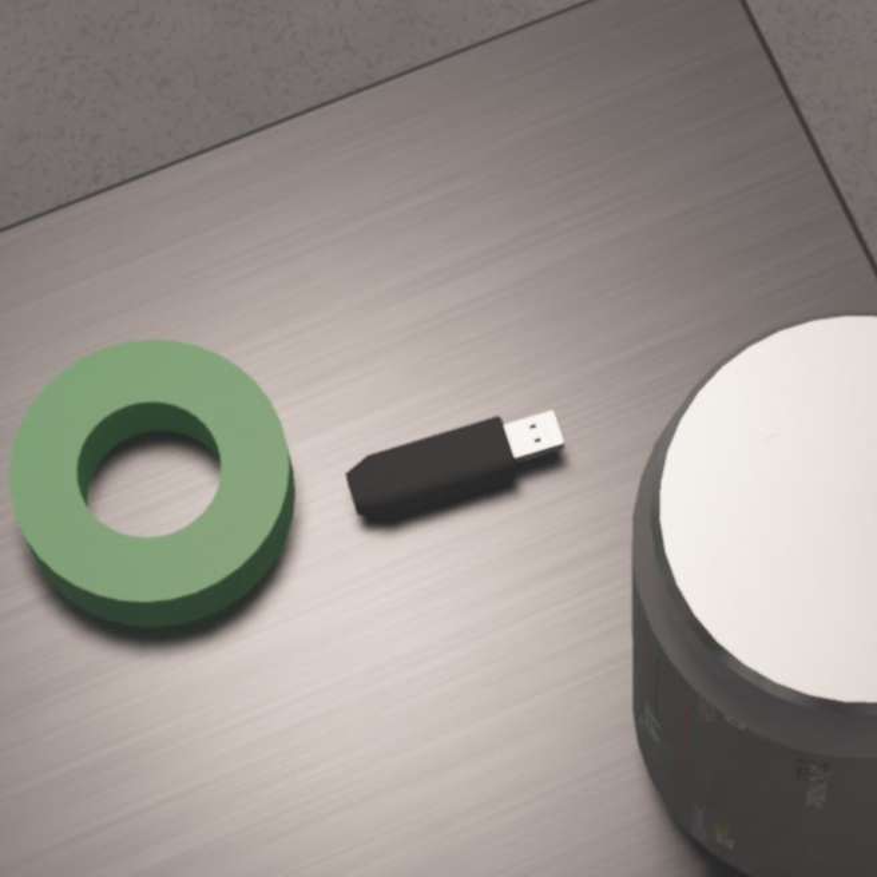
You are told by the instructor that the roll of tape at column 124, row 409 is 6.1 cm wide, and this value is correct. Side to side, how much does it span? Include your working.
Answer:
Physical span ≈ 6.1 cm (given)
So the width is 6.1 cm.
